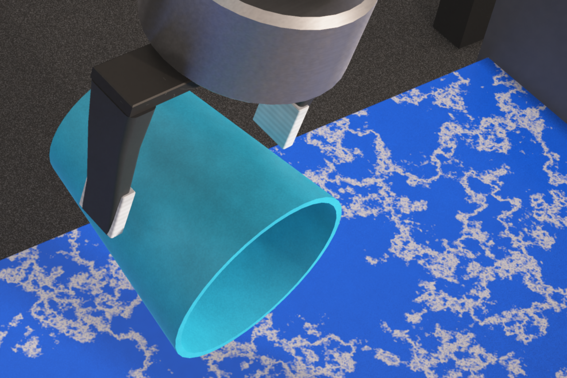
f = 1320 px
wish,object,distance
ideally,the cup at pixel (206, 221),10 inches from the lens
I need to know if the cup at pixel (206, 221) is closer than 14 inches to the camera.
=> No
